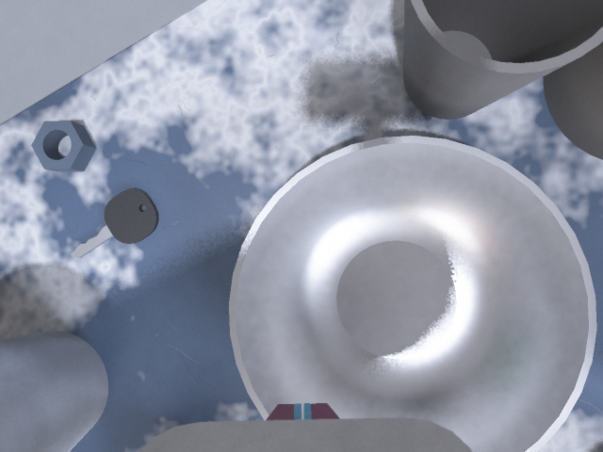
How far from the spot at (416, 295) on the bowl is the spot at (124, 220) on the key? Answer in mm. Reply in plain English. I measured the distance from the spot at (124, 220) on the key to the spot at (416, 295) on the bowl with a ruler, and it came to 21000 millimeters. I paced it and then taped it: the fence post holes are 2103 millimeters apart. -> About 161 millimeters, going by the photo. Is 21000 millimeters a typo?
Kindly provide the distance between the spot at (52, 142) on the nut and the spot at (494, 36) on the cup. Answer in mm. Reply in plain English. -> approx 236 millimeters
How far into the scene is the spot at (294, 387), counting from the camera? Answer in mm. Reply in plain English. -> I'd say 227 millimeters.
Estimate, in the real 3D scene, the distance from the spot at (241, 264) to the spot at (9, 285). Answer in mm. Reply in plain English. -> Straight line: 155 millimeters.
